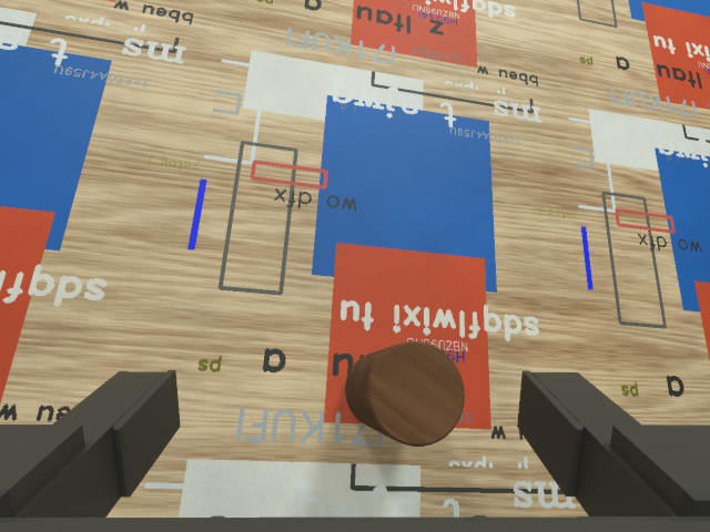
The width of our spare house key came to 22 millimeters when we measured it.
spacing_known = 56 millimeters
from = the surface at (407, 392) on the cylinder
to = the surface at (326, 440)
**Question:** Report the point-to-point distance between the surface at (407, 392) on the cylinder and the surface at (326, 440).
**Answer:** 56 millimeters

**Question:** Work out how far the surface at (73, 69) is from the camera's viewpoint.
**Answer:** 186 millimeters

